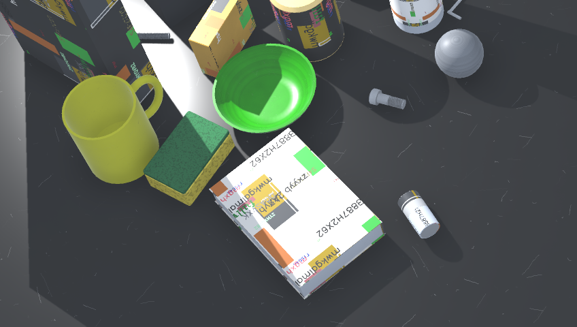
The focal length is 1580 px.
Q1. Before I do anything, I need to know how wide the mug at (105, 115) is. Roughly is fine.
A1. 0.1 meters.

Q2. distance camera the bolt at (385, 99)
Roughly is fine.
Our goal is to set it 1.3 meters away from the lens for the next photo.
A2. 1.8 meters.

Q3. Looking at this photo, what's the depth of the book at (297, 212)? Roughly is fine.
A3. 1.8 meters.

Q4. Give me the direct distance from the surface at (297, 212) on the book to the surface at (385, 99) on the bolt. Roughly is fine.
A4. 0.2 meters.

